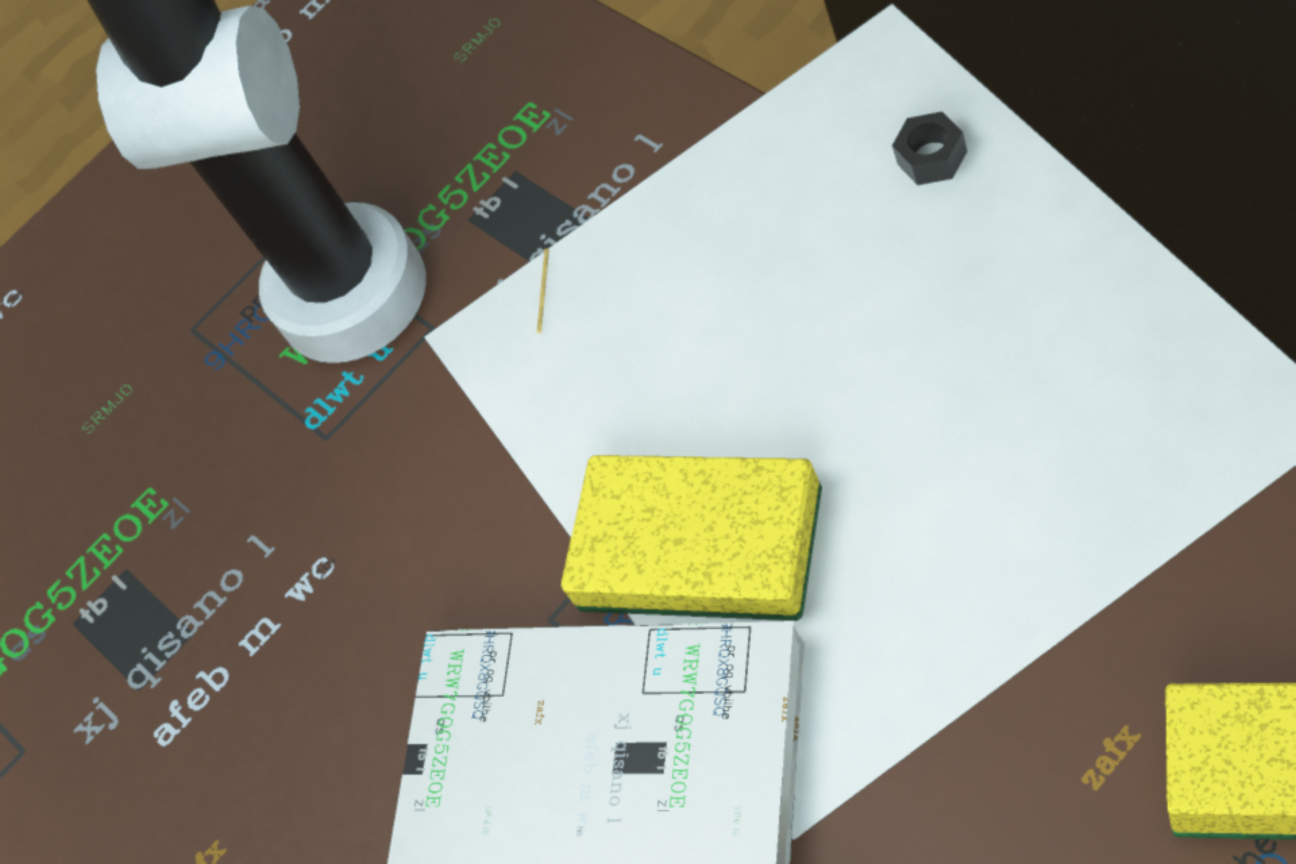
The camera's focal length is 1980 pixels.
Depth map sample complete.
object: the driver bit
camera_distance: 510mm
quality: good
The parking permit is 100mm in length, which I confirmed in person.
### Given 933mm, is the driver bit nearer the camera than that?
Yes

